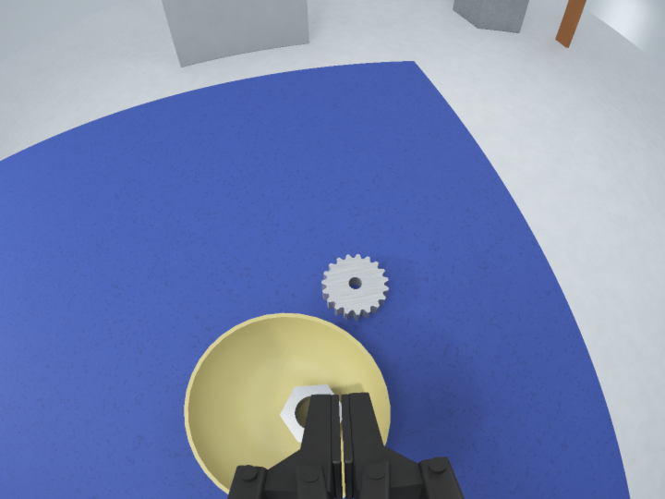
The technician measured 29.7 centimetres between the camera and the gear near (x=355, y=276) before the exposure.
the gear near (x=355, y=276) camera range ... 29.7 centimetres
